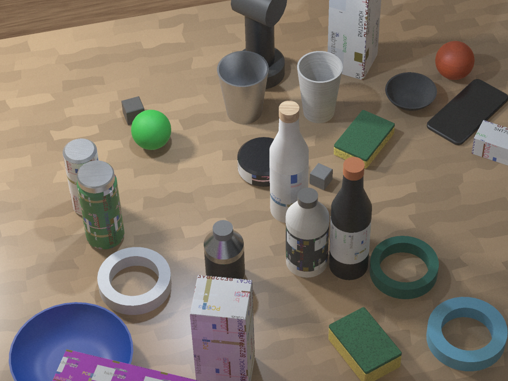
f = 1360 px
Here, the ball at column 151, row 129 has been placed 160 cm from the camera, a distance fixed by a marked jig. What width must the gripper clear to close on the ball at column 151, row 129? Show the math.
Distance from the camera = 160.0 cm (from the question)
Edge pixels: (131, 129), (171, 129)
Span in pixels = 171 - 131 = 40 px
Real span = distance from the camera * span in pixels / focal length = 160.0 * 40 / 1360 = 4.7 cm
